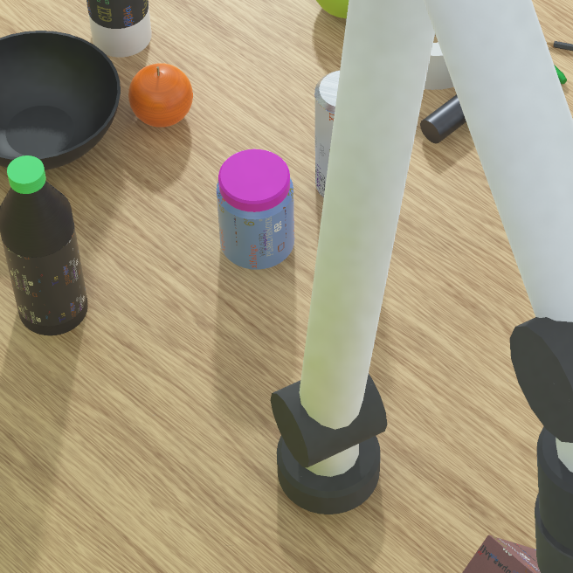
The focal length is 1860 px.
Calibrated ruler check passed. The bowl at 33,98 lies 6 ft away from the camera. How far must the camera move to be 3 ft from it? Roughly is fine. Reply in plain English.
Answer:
That would be 3 ft.
